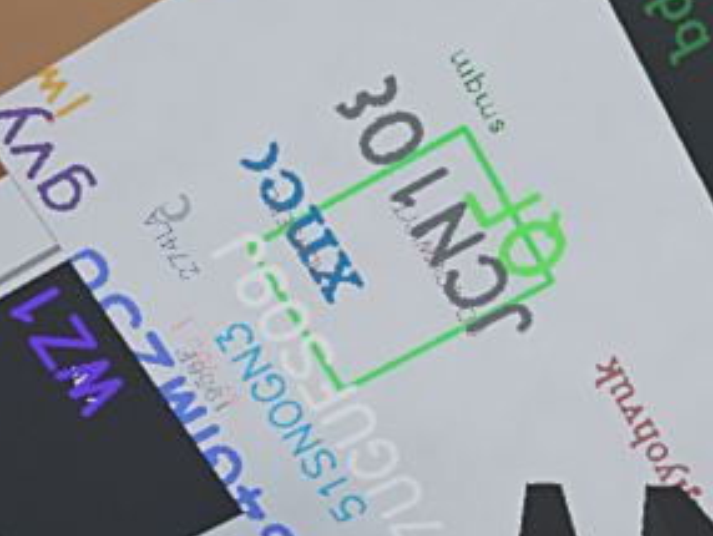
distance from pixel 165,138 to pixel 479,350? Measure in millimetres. Estimated: 64 mm.
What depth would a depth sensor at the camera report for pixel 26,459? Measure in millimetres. I'd estimate 168 mm.
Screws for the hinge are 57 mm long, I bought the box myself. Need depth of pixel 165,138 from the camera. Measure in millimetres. Approximately 145 mm.
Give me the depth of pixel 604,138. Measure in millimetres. That's 137 mm.
